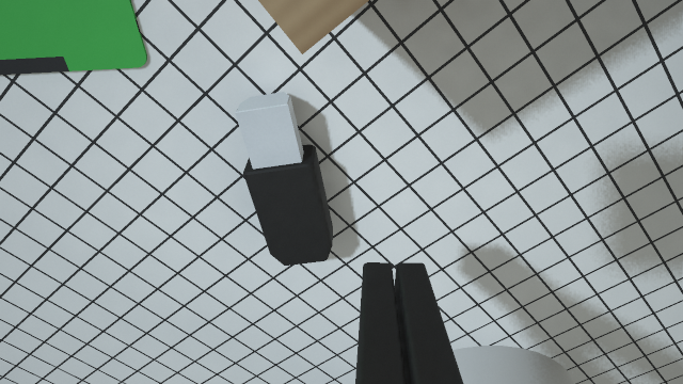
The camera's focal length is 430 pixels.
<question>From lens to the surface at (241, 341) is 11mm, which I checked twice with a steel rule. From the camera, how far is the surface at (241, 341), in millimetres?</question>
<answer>About 173mm, going by the photo. Is 11mm a typo?</answer>
